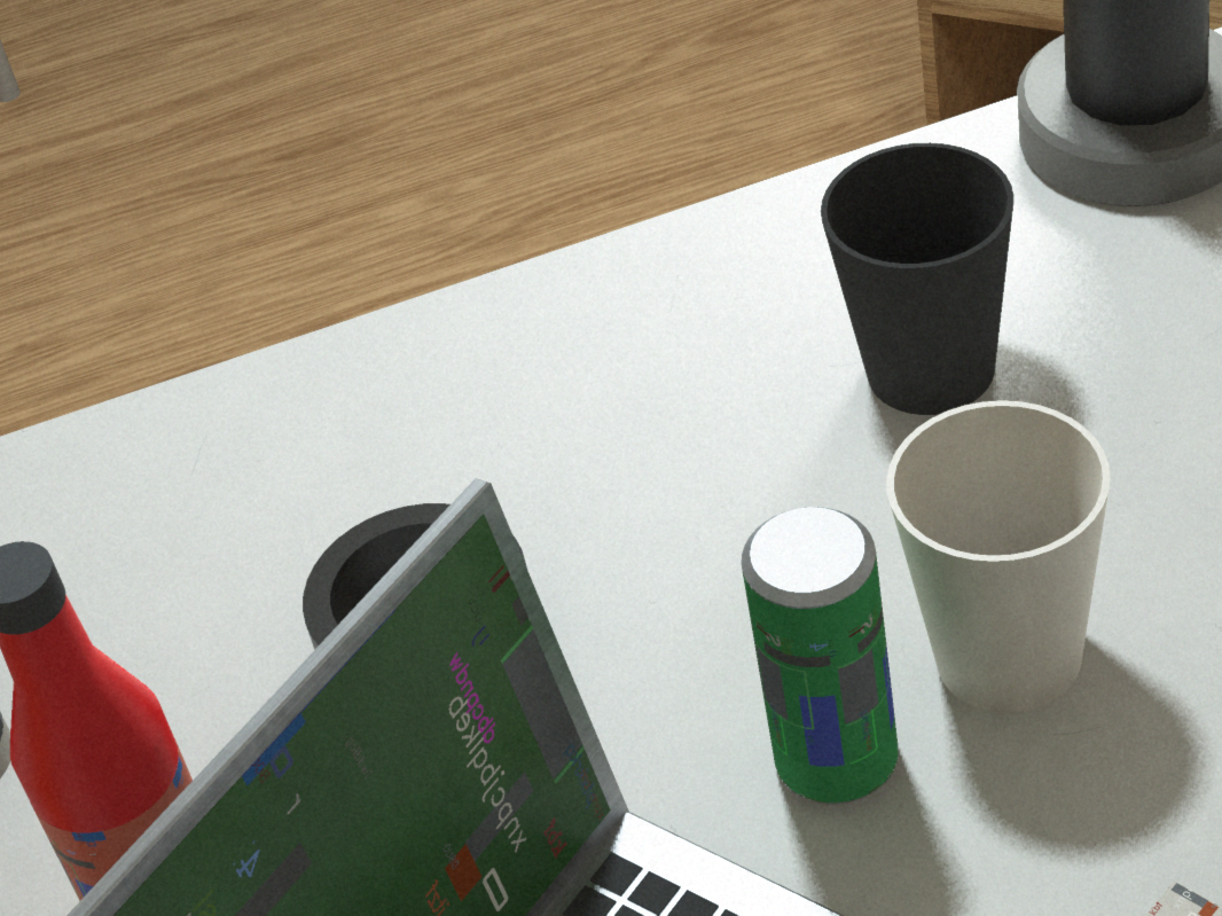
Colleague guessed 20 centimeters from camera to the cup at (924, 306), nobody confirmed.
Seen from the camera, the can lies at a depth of 103 centimeters.
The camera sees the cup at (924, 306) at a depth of 119 centimeters.
